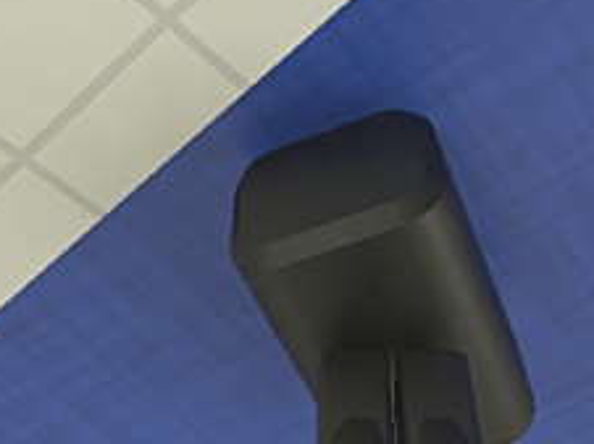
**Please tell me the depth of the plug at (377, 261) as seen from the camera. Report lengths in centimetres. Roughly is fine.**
9 cm from the camera.

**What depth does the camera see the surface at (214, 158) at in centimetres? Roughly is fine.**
11 cm.

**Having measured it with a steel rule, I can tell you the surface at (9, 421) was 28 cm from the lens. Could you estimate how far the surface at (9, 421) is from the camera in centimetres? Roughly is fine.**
It's 28 cm, as stated.

